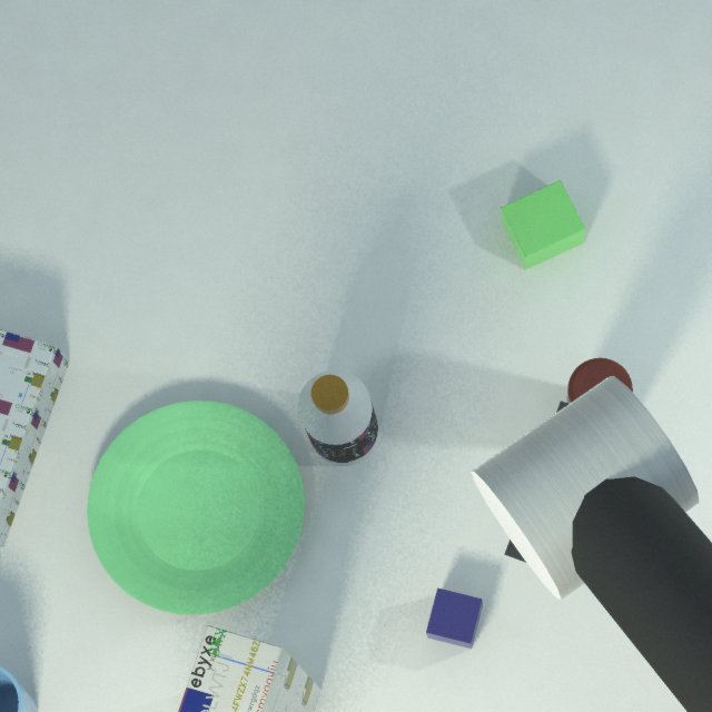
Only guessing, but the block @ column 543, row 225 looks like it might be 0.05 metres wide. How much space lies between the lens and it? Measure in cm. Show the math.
Physical span ≈ 6.2 cm
Edge pixels: (511, 239), (575, 209)
Span in the image = √((575 - 511)² + (239 - 209)²) = 71 px
Focal length ≈ 2230 px
Depth = focal length · physical span / span in the image = 2230 · 6.2 / 71 = 194.7 cm
